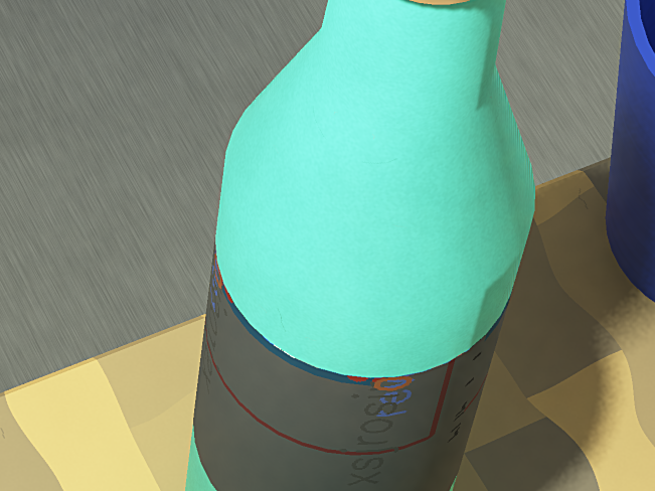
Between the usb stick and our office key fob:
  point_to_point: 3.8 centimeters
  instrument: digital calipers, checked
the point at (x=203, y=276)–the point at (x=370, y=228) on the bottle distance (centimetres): 95
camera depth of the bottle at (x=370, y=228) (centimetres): 50.6
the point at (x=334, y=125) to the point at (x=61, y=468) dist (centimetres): 18
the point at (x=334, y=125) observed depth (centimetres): 49.7
